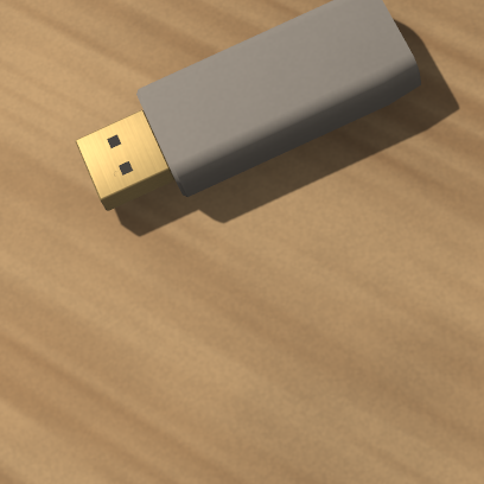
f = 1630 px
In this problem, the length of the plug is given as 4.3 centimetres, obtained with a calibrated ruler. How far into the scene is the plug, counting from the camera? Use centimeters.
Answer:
20.5 centimetres.
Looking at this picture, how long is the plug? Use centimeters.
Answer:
4.3 centimetres.
